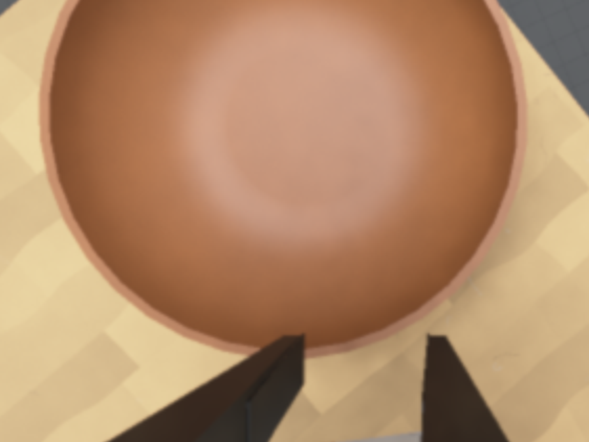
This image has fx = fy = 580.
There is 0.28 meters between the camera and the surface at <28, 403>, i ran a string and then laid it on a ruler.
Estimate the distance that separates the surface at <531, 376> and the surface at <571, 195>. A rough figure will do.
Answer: I get 0.08 meters.
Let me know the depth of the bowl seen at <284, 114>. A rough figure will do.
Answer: The camera is 0.24 meters from the bowl seen at <284, 114>.
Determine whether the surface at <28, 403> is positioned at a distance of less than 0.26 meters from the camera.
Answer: No.
